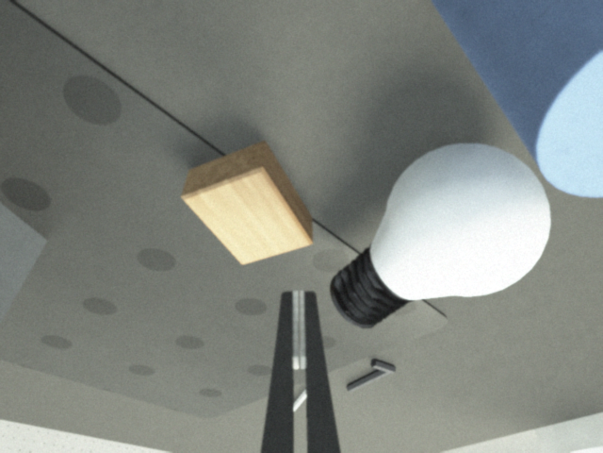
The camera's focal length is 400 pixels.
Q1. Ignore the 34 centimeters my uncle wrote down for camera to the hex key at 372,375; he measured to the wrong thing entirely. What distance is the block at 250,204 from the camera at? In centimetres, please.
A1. 13.4

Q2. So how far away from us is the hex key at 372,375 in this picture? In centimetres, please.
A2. 27.1

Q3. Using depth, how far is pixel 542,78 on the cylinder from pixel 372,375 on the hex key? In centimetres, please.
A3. 25

